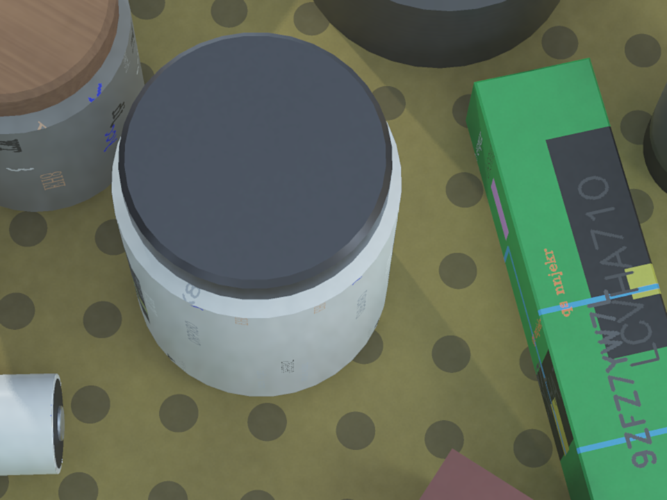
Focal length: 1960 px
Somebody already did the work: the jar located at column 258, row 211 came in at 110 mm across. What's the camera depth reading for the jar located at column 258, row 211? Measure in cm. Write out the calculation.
Physical size = 11.0 cm (your figure)
Opposite edges: (112, 193), (394, 234)
Size in pixels = √((394 - 112)² + (234 - 193)²) = 285 px
Distance from the camera = focal length × physical size / size in pixels = 1960 × 11.0 / 285 = 75.6 cm
